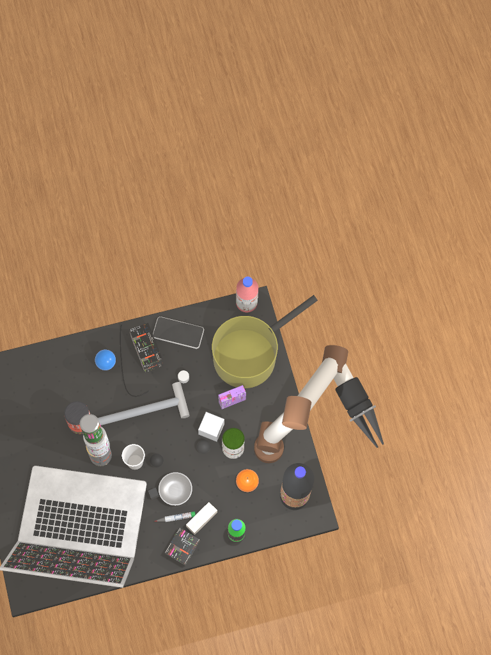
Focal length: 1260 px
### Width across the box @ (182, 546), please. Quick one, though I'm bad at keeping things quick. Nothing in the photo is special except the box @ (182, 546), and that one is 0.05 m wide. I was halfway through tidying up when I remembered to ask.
0.05 m.

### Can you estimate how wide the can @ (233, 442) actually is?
0.04 m.

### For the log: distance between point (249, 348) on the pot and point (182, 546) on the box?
0.47 m.

